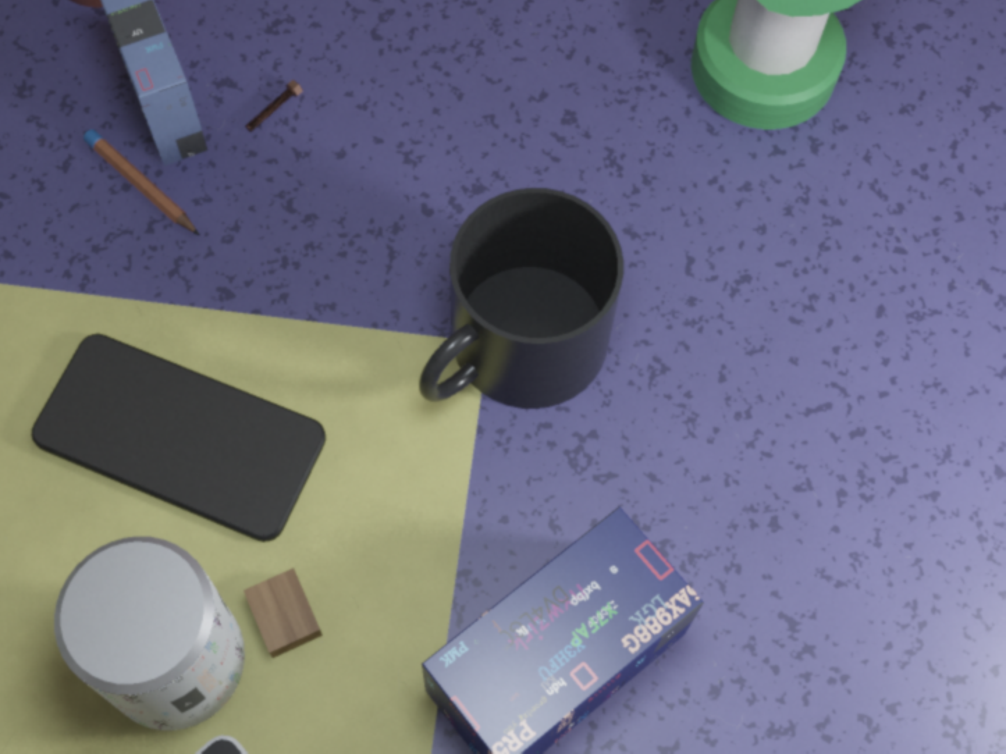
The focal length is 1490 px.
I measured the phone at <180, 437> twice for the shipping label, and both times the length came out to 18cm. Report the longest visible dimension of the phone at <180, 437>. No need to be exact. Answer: Based on your figure, 18cm.
